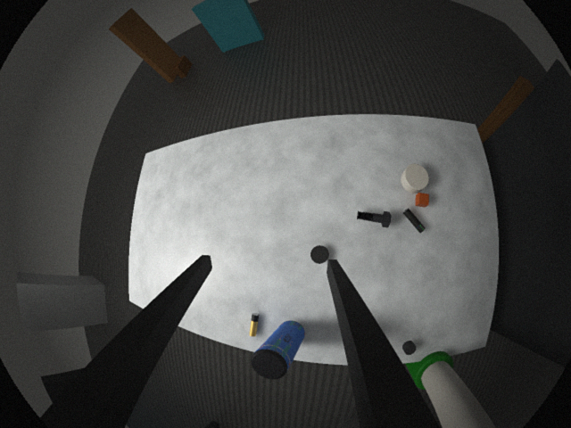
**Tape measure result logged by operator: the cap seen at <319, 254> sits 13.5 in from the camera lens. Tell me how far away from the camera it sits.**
13.5 in

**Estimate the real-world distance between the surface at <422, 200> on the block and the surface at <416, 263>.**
4.5 in

